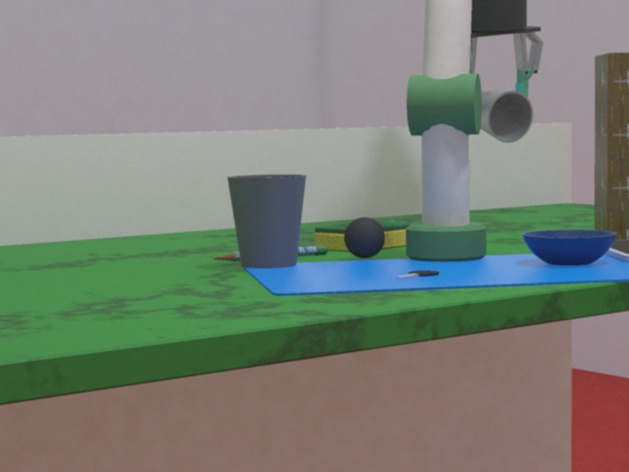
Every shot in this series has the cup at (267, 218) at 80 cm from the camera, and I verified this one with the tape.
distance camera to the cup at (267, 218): 80 cm
